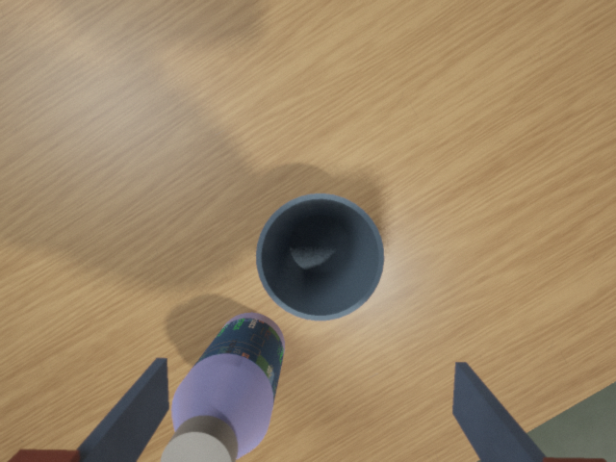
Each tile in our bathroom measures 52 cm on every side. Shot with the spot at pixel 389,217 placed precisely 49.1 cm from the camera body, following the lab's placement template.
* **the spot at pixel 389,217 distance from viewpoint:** 49.1 cm
